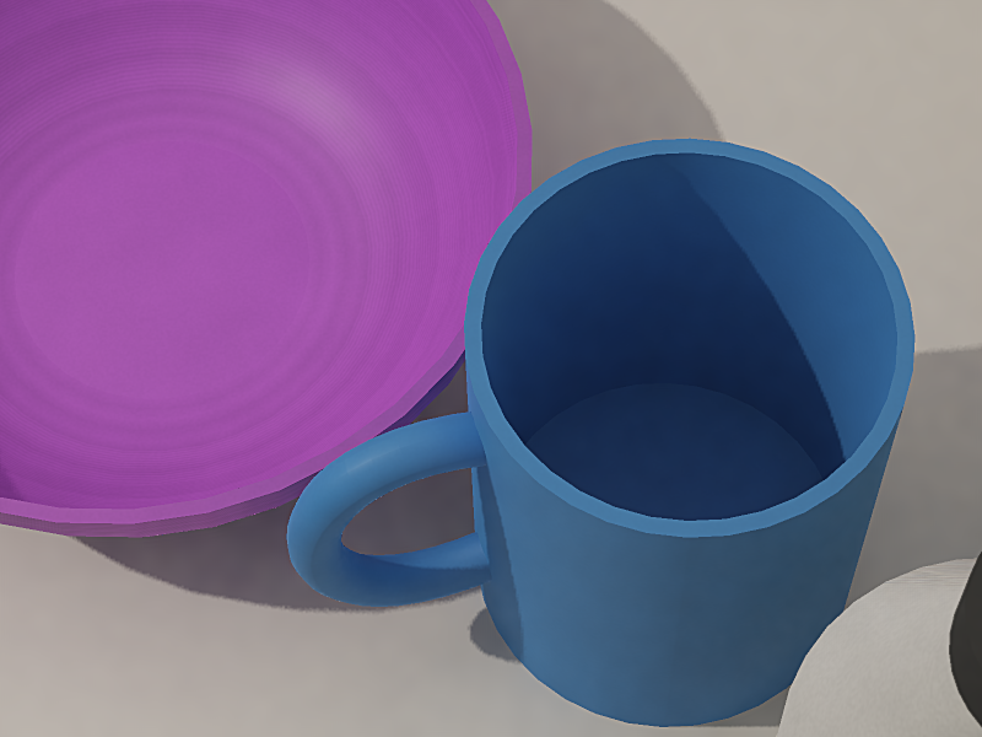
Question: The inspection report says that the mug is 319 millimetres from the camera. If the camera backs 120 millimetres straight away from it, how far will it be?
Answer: 439 millimetres

